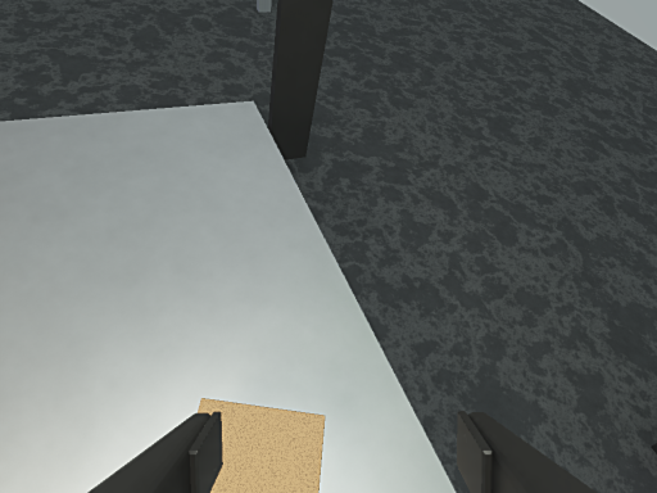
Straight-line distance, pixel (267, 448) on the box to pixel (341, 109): 2.11 m.
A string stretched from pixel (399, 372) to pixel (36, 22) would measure 2.6 m.
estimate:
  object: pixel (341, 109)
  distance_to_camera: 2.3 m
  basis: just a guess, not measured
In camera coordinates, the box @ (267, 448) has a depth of 0.33 m.
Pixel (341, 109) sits 2.23 m from the camera.
